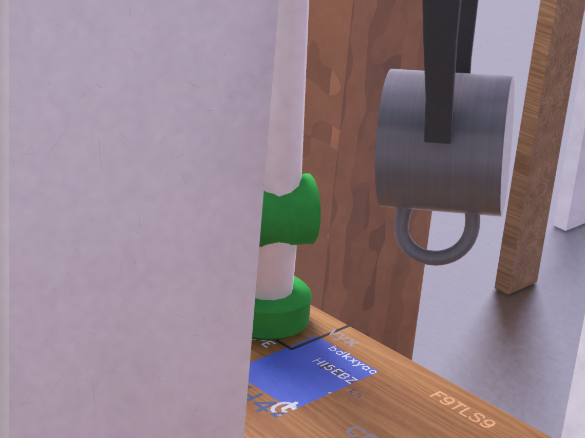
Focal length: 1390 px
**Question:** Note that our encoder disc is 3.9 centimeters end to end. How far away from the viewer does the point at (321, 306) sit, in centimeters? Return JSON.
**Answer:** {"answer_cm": 254}

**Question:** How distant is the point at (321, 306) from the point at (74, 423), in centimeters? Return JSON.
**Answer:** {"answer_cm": 174}

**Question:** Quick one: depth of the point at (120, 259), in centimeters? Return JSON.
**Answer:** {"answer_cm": 79.3}

